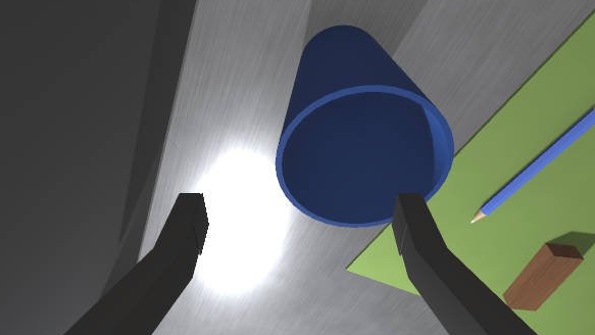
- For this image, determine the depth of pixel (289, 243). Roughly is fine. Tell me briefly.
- In camera coordinates, pixel (289, 243) has a depth of 0.39 m.
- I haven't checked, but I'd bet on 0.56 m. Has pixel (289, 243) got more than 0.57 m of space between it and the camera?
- No
